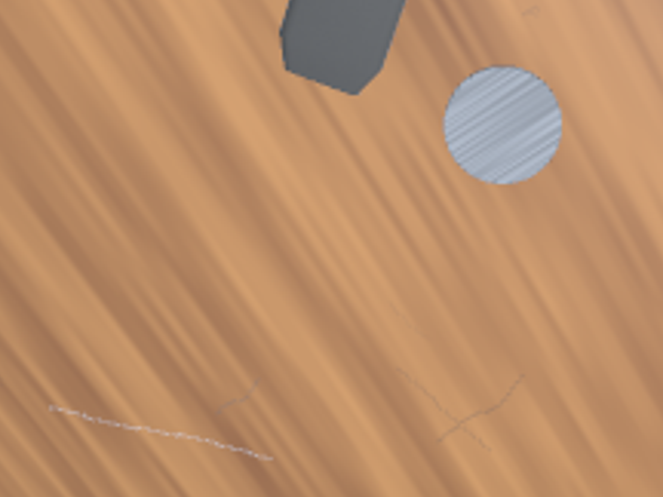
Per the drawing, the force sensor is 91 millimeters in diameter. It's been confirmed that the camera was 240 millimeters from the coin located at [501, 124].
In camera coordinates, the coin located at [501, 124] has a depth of 240 millimeters.
